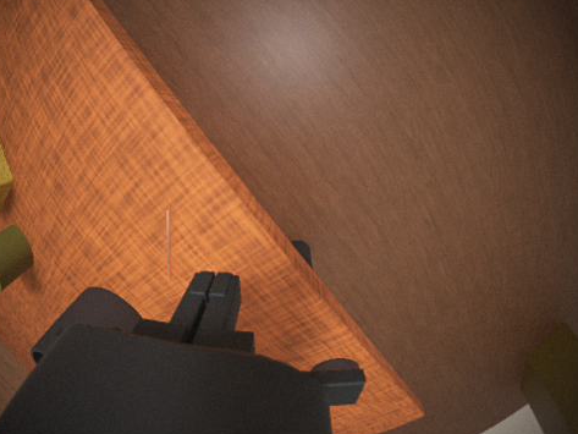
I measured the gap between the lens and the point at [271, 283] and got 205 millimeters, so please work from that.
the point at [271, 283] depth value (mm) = 205
